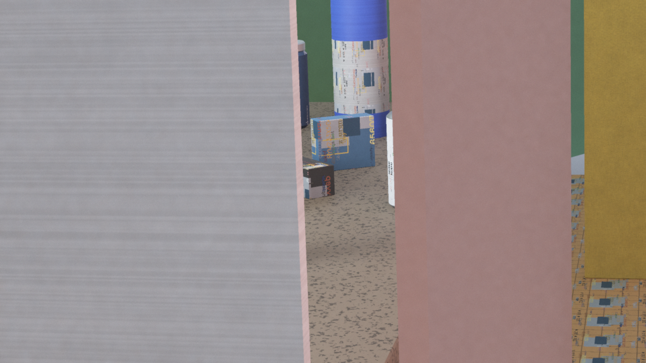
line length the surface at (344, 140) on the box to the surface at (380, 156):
111 millimetres
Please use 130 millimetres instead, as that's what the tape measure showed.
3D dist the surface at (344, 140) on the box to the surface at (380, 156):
130 millimetres
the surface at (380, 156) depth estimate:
2807 millimetres
